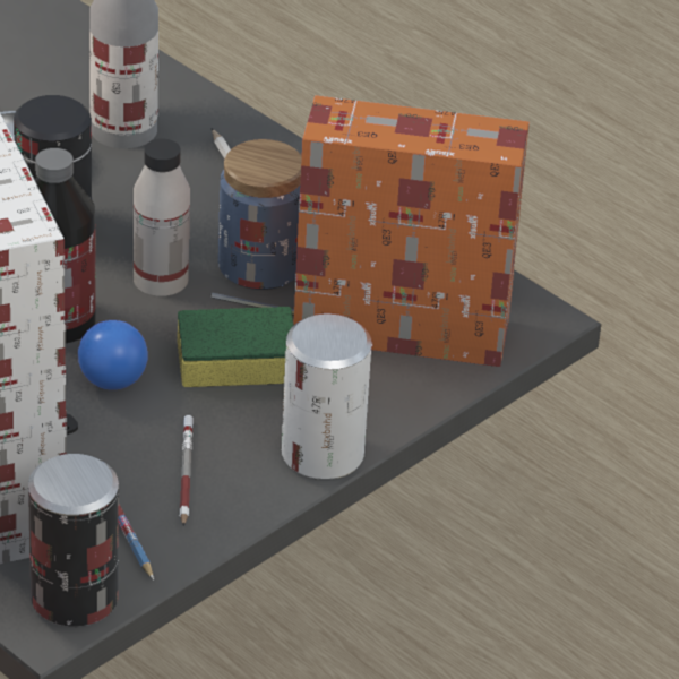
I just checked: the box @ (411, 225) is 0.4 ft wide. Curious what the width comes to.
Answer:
0.4 ft
